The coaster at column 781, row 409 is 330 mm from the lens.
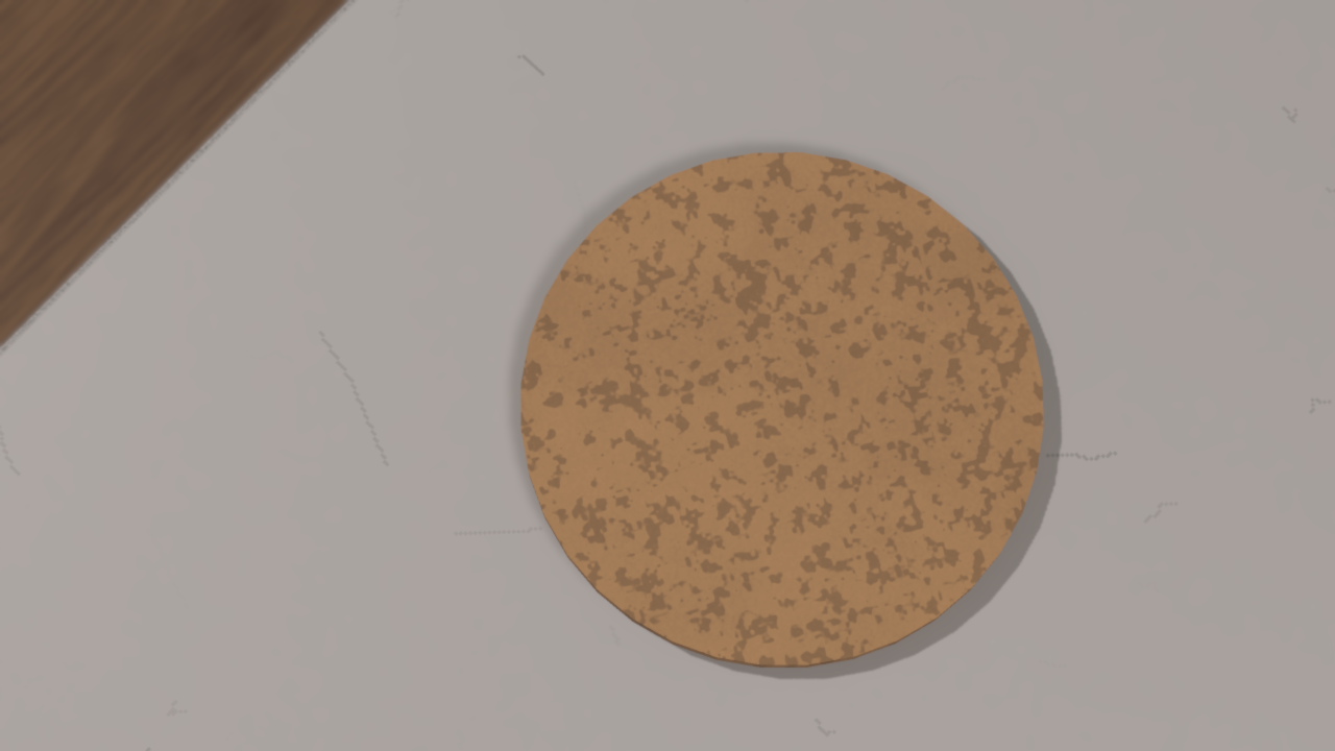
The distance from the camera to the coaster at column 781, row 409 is 330 mm.
